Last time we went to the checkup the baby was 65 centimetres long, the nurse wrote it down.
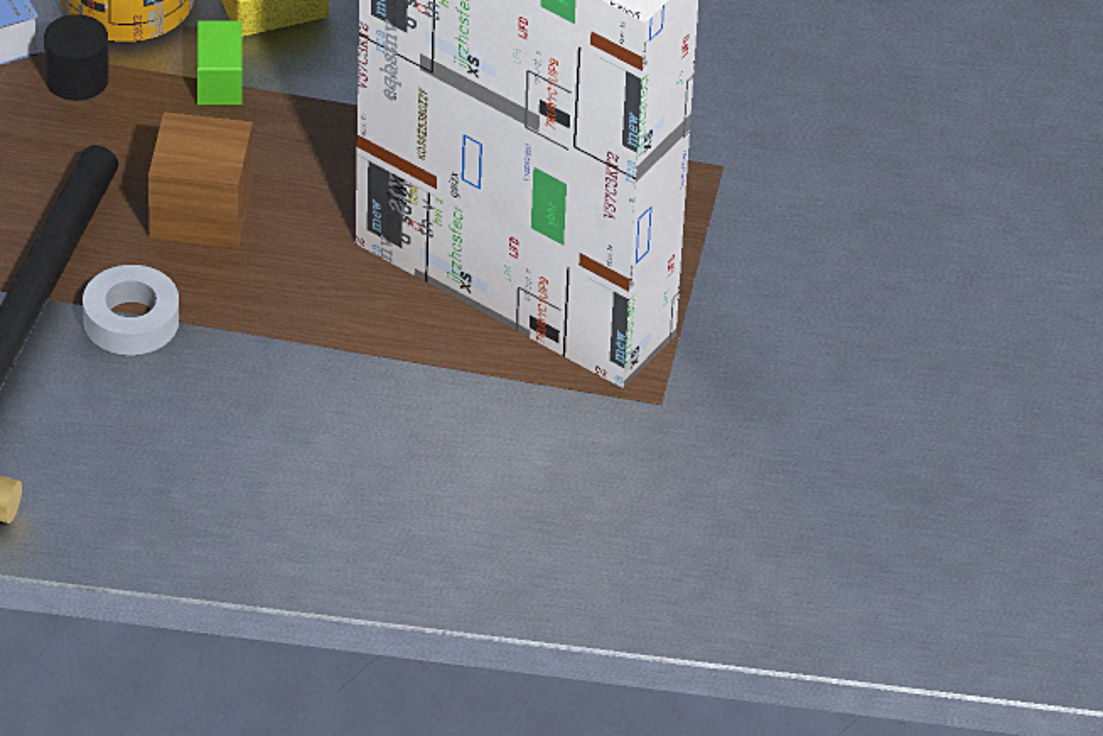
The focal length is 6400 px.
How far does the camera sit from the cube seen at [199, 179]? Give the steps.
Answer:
Real span ≈ 6.8 cm
Endpoints: (148, 174), (252, 186)
Apparent span = √((252 − 148)² + (186 − 174)²) = 105 px
Distance = focal length × real span / apparent span = 6400 × 6.8 / 105 = 414.5 cm
